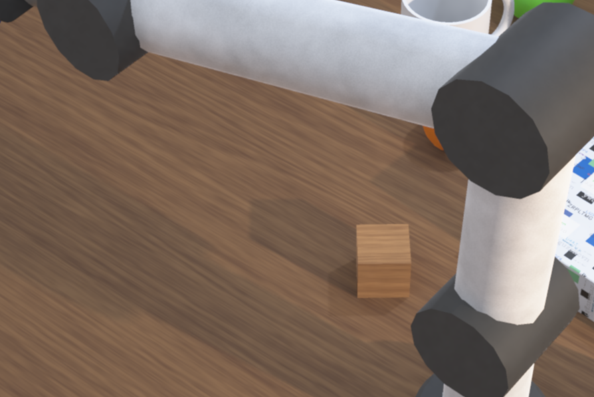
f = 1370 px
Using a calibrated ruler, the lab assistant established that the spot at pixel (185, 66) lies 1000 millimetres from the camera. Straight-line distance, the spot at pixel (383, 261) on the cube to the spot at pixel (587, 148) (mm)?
Approx. 165 millimetres.
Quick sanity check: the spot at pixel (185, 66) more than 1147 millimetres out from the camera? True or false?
False.
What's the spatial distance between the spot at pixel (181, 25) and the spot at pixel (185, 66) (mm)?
Approx. 353 millimetres.
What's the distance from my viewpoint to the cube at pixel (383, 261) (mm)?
Approx. 825 millimetres.
